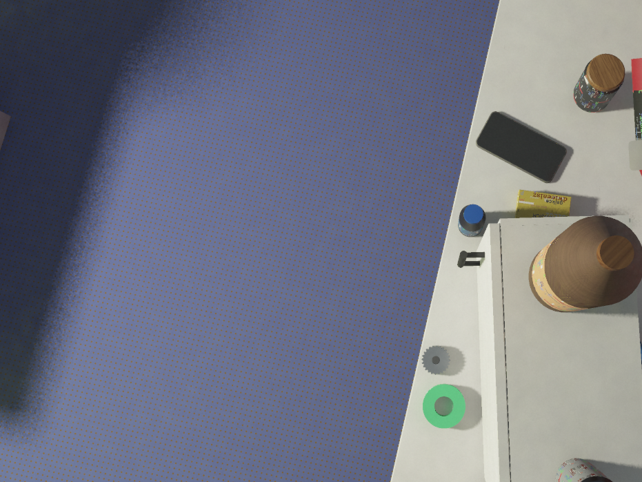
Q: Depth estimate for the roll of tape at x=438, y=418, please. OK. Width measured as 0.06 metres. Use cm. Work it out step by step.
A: Real size = 6.0 cm (given)
Opposite edges: (423, 406), (465, 406)
Size in pixels = 465 - 423 = 42 px
Focal length ≈ 810 px
Depth = focal length × real size / size in pixels = 810 × 6.0 / 42 = 115.7 cm
